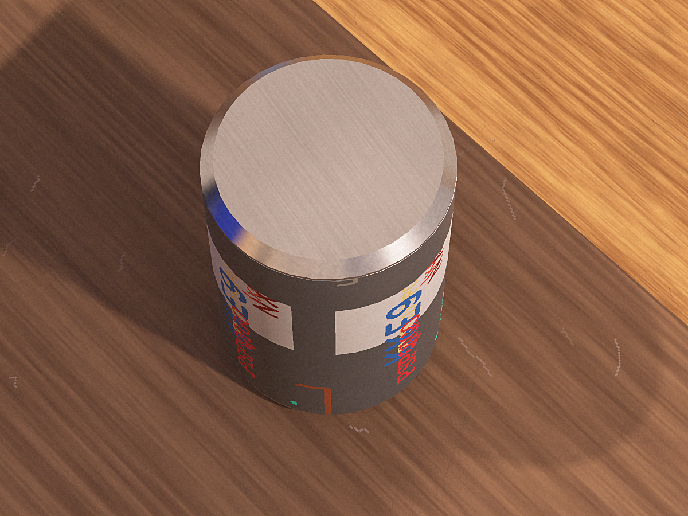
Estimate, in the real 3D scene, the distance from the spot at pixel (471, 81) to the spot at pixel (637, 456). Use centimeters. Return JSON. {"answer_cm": 101.8}
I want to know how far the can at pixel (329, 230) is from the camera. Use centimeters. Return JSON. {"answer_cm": 51.2}
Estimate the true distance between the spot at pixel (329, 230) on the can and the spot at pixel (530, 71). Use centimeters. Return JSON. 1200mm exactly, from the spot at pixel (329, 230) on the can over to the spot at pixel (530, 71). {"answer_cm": 120}
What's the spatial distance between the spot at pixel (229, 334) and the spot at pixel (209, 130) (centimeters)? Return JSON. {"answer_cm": 9.3}
